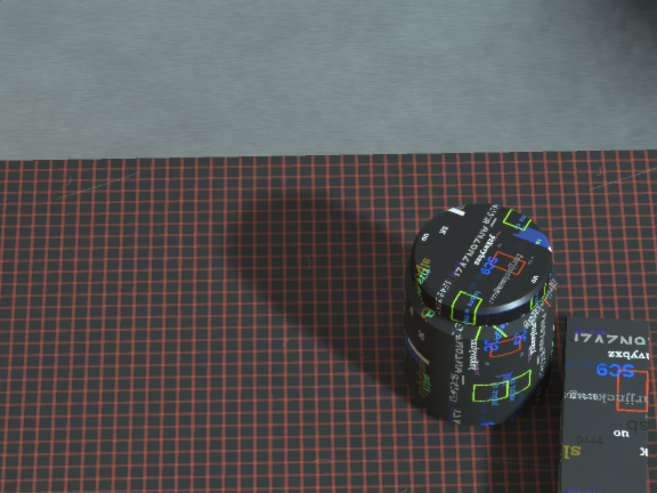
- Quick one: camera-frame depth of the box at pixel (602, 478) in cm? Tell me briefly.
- Roughly 168 cm.
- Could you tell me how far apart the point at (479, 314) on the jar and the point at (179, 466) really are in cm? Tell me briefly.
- Around 18 cm.
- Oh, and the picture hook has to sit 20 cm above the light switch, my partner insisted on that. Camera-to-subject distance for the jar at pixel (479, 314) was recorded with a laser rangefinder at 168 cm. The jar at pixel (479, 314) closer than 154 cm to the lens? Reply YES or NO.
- NO
